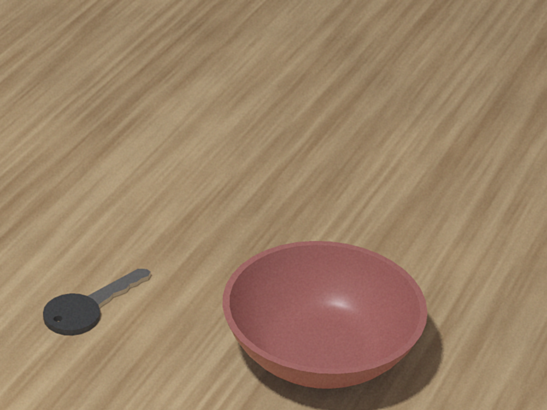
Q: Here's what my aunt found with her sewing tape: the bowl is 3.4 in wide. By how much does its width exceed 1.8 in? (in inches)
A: 1.6 in
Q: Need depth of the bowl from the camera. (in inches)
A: Around 25.7 in
